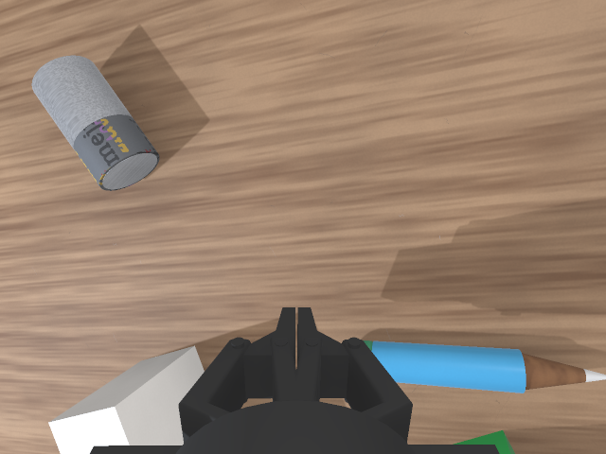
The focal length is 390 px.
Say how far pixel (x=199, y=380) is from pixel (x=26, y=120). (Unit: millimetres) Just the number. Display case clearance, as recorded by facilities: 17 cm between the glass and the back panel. 210
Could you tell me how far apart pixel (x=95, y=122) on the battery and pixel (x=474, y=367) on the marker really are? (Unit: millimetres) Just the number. 203
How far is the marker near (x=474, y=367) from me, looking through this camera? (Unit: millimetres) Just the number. 163
